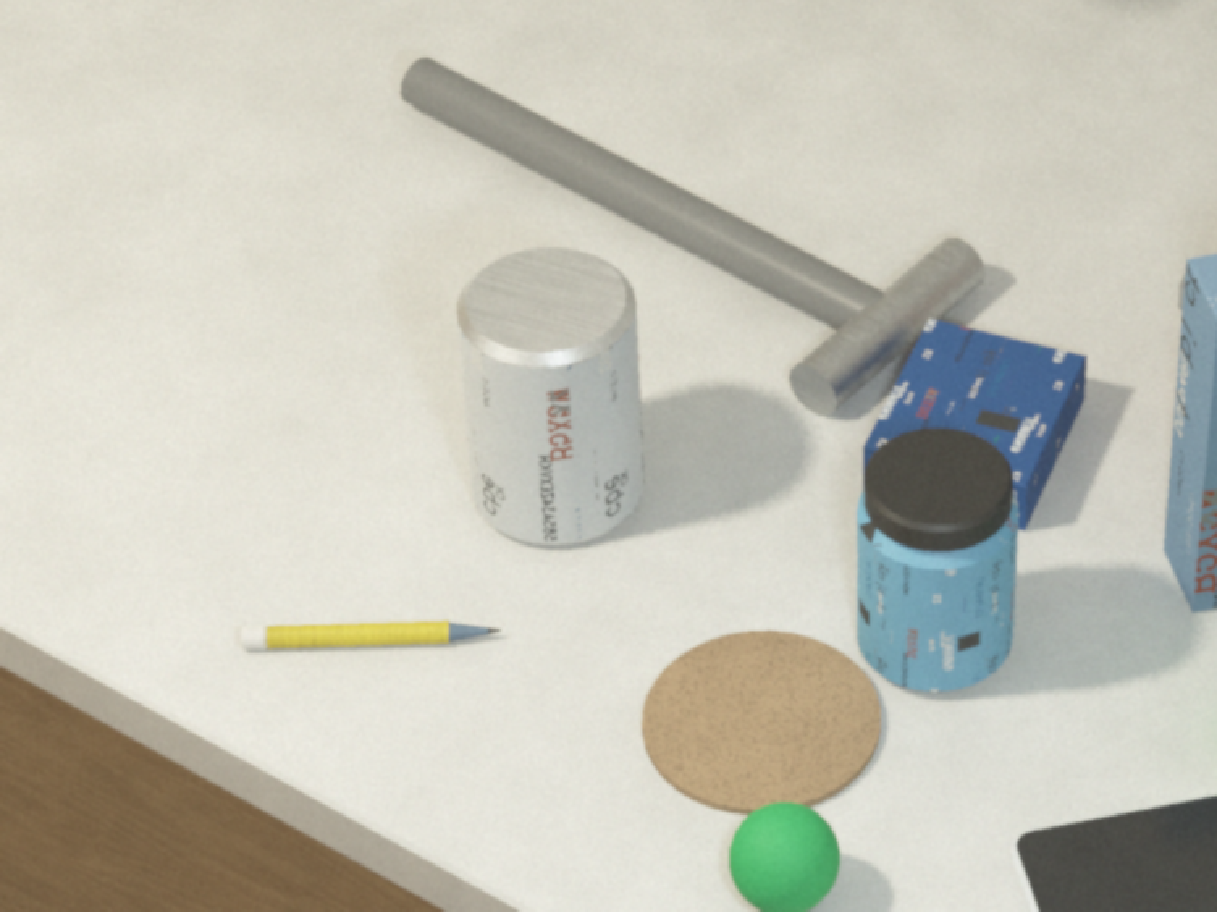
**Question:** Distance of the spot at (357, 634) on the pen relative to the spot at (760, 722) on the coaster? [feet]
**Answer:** about 0.6 feet

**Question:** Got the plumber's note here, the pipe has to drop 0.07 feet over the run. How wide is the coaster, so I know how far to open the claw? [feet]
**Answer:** about 0.3 feet

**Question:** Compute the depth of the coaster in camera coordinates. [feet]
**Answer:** about 4.9 feet

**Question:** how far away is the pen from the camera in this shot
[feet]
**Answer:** about 4.9 feet

